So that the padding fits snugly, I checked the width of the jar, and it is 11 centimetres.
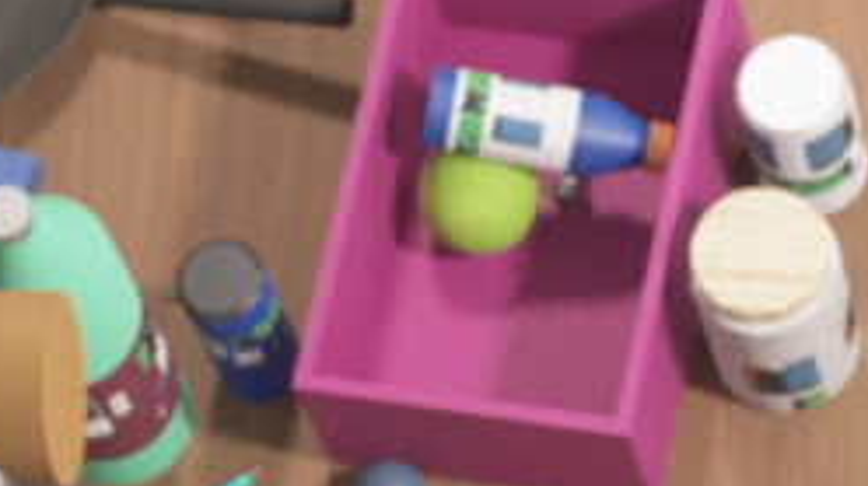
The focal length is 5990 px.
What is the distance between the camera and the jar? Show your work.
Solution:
True size = 11.0 cm (from the question)
Edges: (704, 323), (843, 276)
Apparent size = sqrt((843 - 704)**2 + (323 - 276)**2) = 147 px
Distance = focal length * true size / apparent size = 5990 * 11.0 / 147 = 448.2 cm
